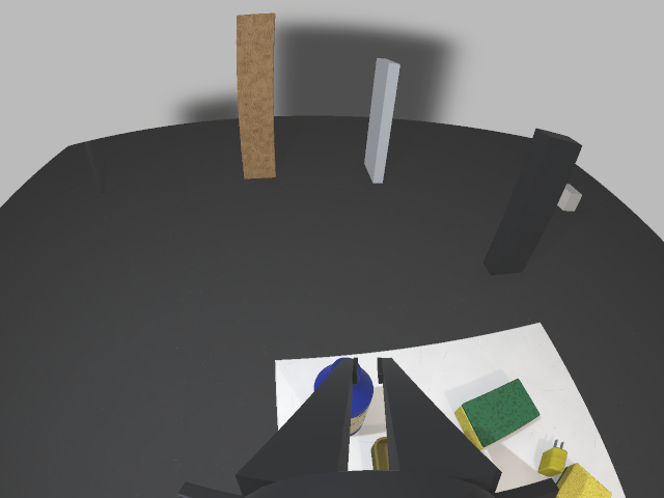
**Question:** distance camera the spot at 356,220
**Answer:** 2.22 m

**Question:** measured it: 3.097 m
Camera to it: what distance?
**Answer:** 3.097 m

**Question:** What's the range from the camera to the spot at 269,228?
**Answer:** 2.941 m

